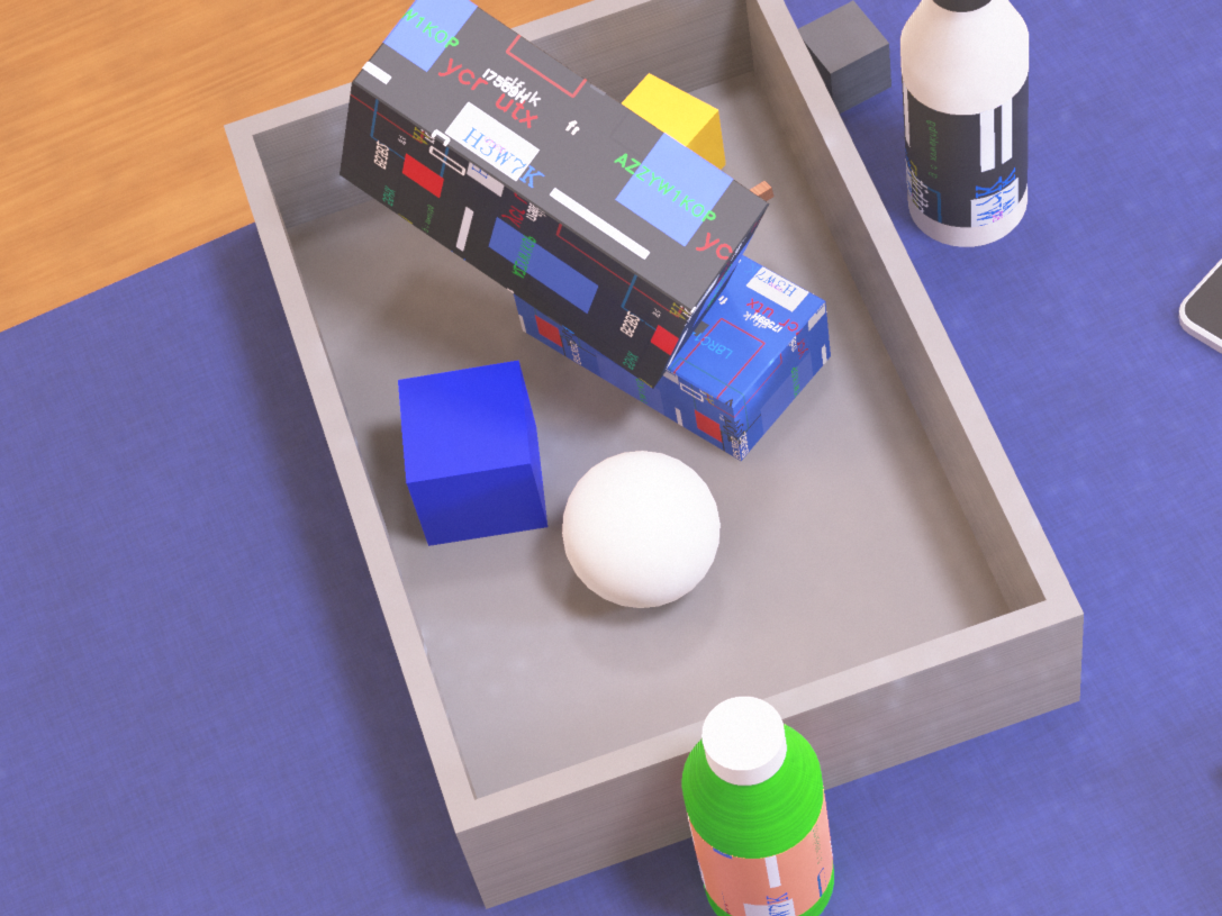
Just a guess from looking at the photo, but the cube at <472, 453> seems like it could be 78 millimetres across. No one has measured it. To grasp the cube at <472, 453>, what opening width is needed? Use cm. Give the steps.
Distance: about 120.7 cm
Edge pixels: (404, 464), (538, 443)
Size in the image = sqrt((538 - 404)^2 + (464 - 443)^2) = 136 px
Focal length: about 2810 px
Actual size = distance * size in the image / focal length = 120.7 * 136 / 2810 = 5.8 cm
